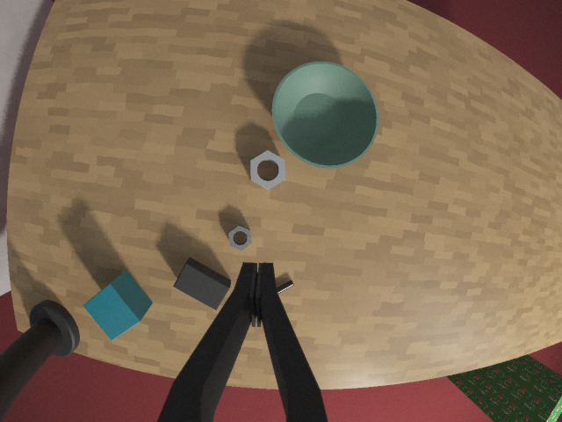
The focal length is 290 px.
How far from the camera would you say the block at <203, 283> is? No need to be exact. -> 31 centimeters
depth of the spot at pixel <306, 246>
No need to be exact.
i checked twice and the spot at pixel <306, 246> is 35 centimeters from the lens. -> 35 centimeters
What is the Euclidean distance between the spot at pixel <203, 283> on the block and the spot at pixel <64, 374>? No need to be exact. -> 138 centimeters
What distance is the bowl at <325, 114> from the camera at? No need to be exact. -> 33 centimeters
